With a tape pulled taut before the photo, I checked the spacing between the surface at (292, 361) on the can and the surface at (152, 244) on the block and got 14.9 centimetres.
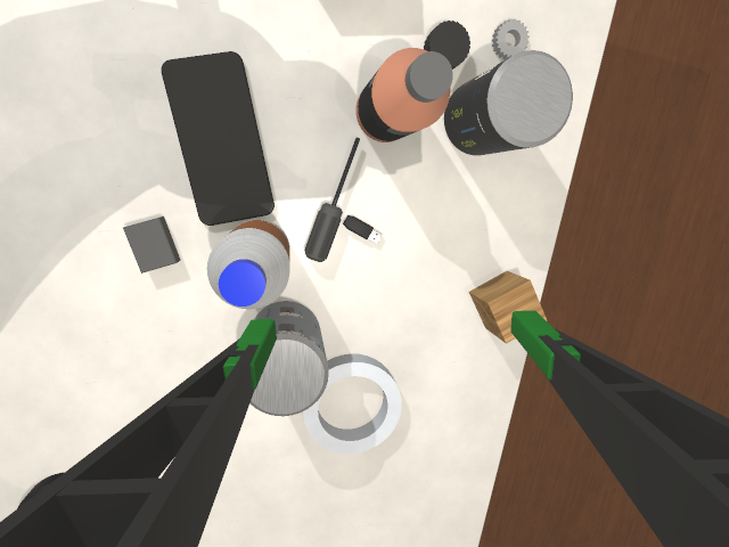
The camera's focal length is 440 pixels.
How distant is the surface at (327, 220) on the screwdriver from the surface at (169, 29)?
18.4 centimetres

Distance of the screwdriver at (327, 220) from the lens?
35.4 centimetres

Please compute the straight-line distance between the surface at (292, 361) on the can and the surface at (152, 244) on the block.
14.9 centimetres

